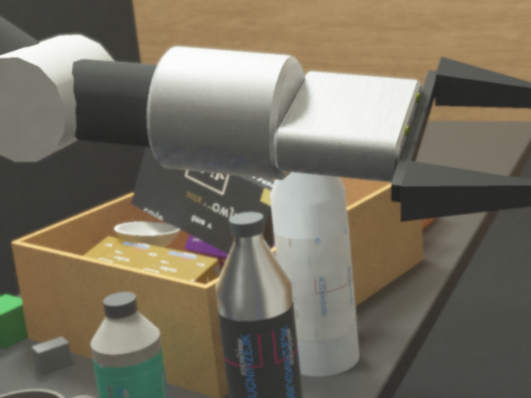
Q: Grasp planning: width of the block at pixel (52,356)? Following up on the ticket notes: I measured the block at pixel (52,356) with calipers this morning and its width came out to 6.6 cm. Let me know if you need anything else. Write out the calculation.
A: Real size = 6.6 cm, as given
There's nothing to calculate: the width is 6.6 cm.
